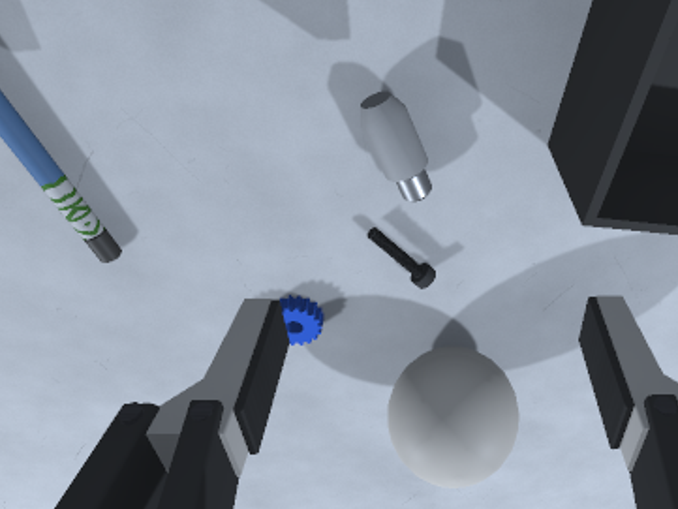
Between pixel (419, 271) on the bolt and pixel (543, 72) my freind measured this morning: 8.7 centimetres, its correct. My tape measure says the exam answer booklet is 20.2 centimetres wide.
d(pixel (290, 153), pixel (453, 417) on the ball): 11.3 centimetres.
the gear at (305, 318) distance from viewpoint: 22.3 centimetres.
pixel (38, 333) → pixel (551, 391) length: 23.2 centimetres.
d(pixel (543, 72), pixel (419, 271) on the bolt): 8.7 centimetres.
